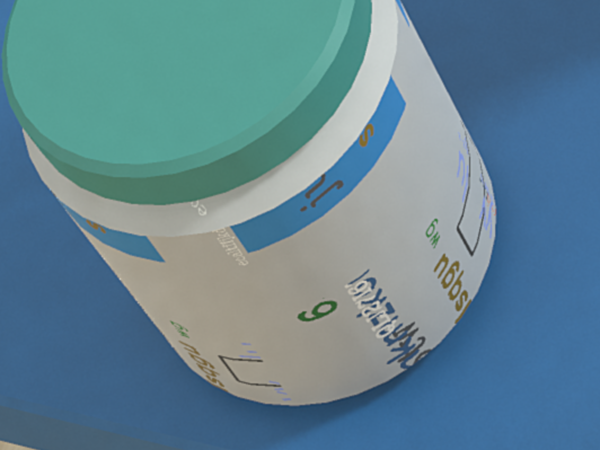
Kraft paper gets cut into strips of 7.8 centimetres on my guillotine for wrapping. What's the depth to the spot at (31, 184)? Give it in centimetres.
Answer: I'd estimate 67.7 centimetres.
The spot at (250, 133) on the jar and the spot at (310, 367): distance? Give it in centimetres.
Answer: Close to 8.2 centimetres.
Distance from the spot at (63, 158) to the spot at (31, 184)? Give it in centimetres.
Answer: Approximately 13.6 centimetres.
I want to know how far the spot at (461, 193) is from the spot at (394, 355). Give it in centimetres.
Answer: My estimate is 4 centimetres.
